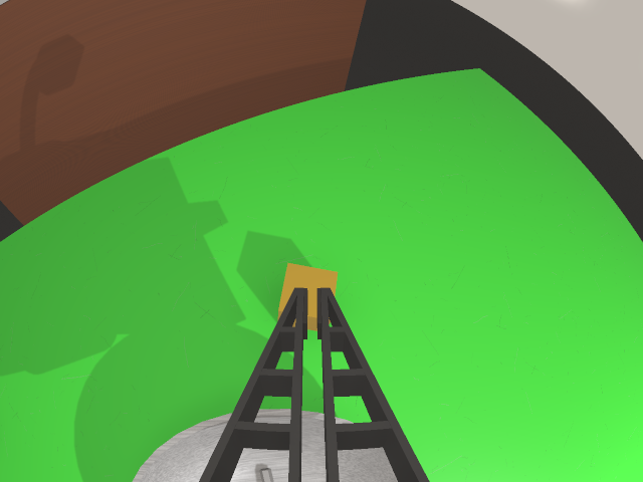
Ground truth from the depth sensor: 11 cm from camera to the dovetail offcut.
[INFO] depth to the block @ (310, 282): 17.7 cm
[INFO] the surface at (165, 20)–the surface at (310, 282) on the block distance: 50.9 cm
